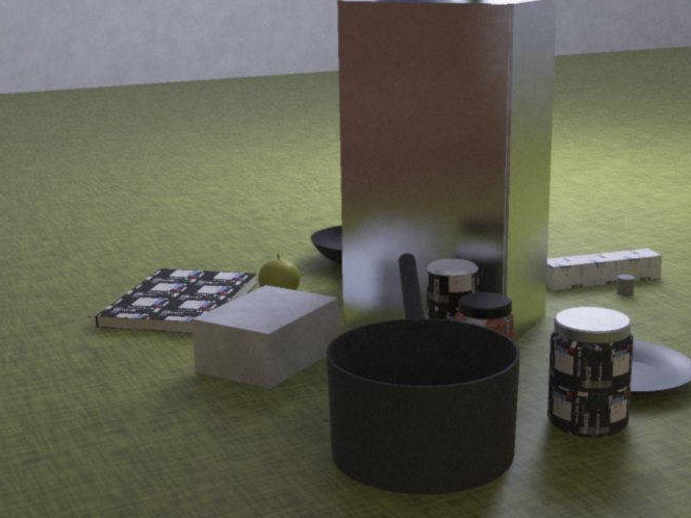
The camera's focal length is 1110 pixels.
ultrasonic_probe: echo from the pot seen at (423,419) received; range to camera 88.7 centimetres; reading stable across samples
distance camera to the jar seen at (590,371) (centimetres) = 98.2
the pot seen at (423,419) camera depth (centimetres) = 88.7
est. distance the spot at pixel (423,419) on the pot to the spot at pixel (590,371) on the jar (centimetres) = 18.4
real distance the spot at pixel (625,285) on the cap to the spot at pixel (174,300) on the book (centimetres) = 56.2
